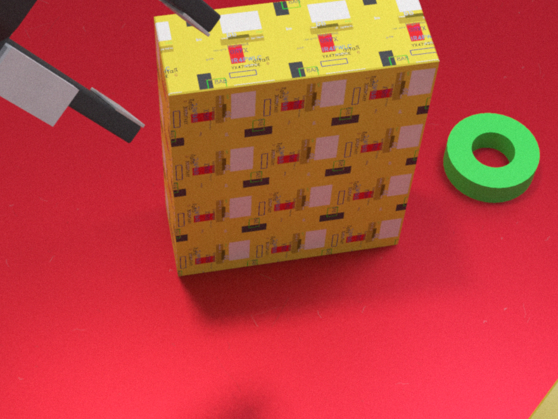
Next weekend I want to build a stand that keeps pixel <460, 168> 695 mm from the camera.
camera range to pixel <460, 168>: 905 mm
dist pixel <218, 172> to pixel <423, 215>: 195 mm
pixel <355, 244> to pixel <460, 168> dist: 99 mm
